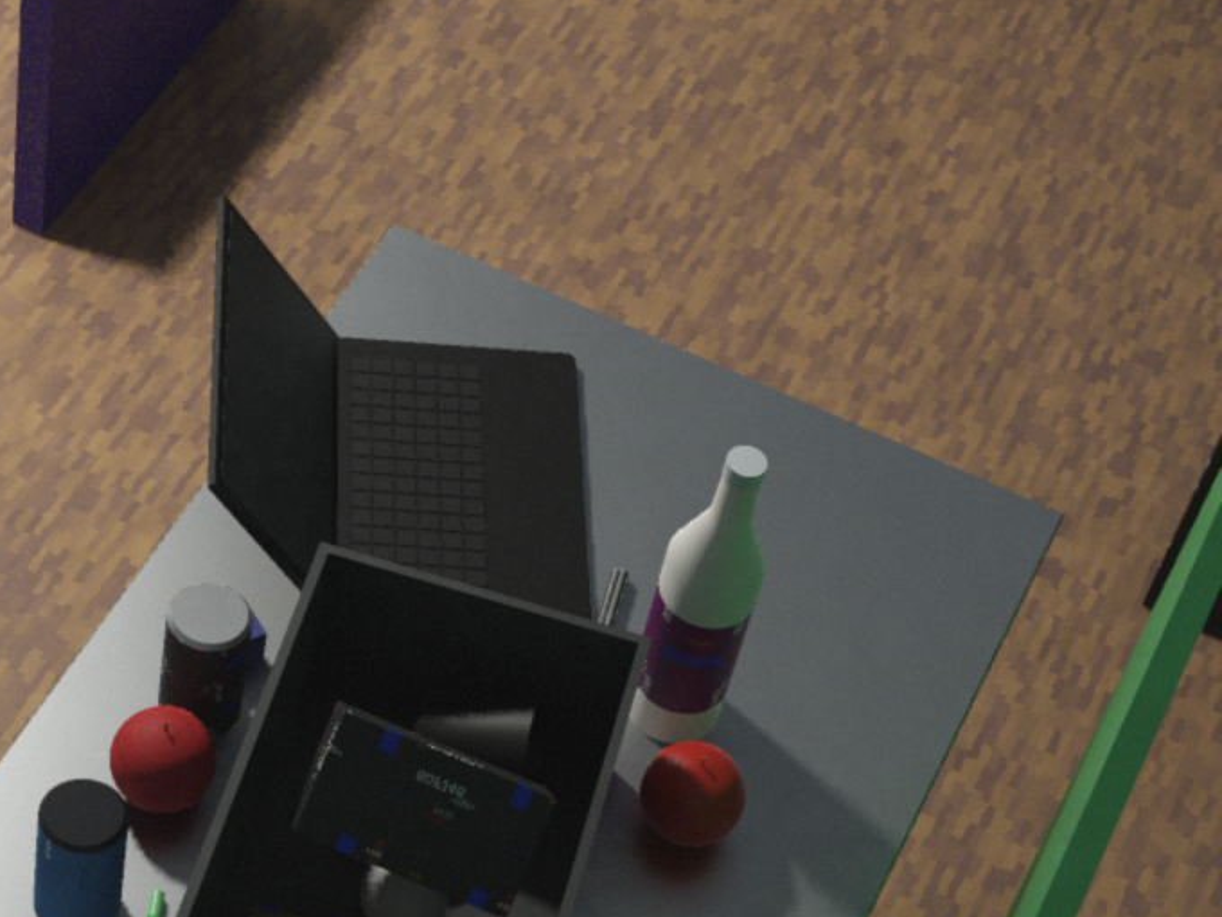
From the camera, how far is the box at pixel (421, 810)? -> 2.34 meters.
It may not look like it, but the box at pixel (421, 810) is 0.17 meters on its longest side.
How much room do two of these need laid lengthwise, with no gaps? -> 0.34 meters.
